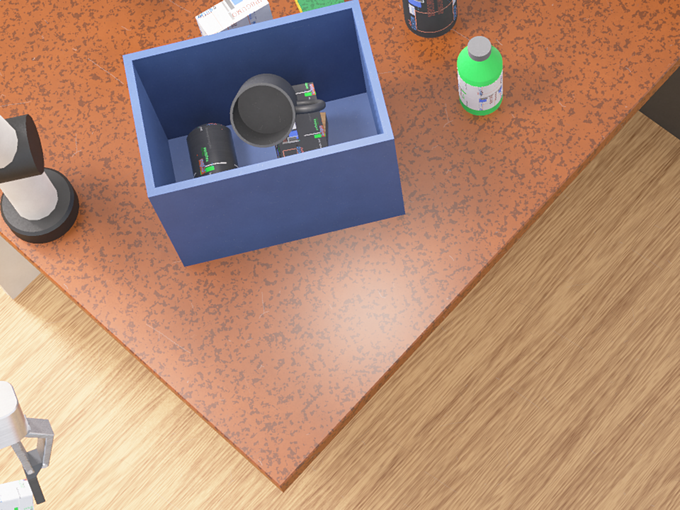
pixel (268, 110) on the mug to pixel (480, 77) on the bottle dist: 0.28 m.
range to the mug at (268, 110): 1.91 m.
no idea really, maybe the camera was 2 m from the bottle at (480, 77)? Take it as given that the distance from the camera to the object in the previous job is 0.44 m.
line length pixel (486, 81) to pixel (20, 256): 1.16 m.
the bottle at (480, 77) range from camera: 1.94 m.
